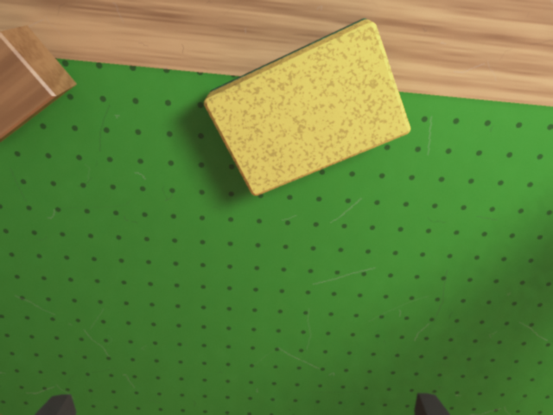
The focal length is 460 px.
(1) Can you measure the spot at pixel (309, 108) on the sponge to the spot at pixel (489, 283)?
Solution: Roughly 20.2 centimetres
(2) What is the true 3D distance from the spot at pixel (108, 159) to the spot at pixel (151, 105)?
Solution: Roughly 4.9 centimetres
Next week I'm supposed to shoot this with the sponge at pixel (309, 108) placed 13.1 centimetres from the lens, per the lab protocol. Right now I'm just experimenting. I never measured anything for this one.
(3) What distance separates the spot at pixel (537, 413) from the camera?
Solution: Roughly 41.6 centimetres
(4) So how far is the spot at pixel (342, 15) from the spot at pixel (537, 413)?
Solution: Roughly 38.8 centimetres
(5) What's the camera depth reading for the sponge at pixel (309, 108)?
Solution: Roughly 26.1 centimetres
